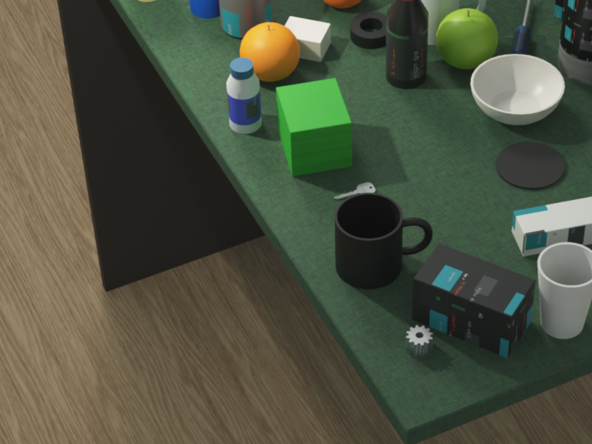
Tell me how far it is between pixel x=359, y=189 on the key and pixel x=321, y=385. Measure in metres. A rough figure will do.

It comes to 1 m.

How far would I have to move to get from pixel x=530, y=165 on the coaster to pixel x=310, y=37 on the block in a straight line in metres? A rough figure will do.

0.4 m

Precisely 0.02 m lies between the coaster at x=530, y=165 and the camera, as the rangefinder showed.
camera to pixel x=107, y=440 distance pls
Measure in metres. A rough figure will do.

The depth is 3 m.

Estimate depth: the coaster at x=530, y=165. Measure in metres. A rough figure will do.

It looks closer to 2.2 m, so I'd double-check that 0.02 m.

